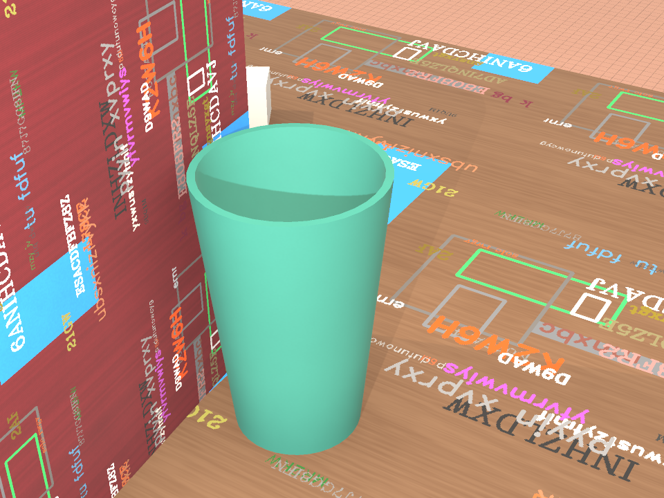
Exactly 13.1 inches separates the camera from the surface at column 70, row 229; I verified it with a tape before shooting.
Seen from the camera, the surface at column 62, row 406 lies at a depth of 13.9 inches.
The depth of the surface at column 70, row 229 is 13.1 inches.
